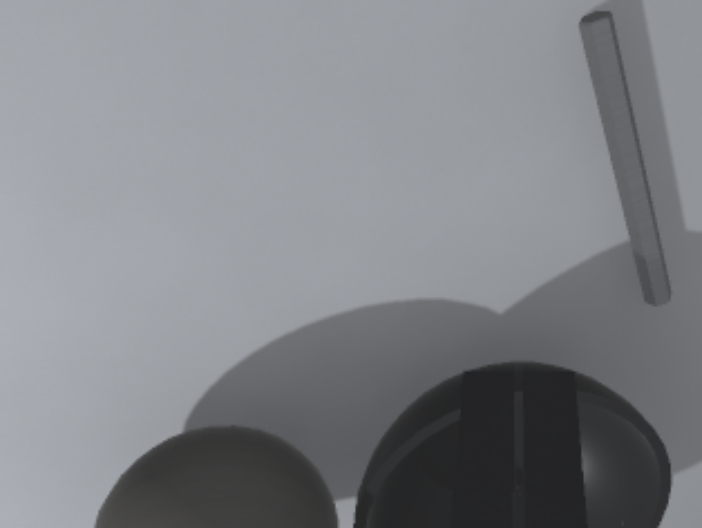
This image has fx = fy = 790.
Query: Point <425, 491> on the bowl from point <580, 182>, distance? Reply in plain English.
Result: Straight-line distance, point <425, 491> on the bowl to point <580, 182>: 10 cm.
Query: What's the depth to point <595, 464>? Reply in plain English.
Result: Measured from the camera, point <595, 464> is 21.8 cm away.
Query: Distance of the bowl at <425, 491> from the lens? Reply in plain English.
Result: The bowl at <425, 491> has a depth from the camera of 22.6 cm.
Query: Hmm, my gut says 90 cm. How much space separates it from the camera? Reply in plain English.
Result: The depth at the bowl at <425, 491> is 22.6 cm.
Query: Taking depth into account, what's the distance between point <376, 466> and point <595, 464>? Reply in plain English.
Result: Straight-line distance, point <376, 466> to point <595, 464>: 7.3 cm.
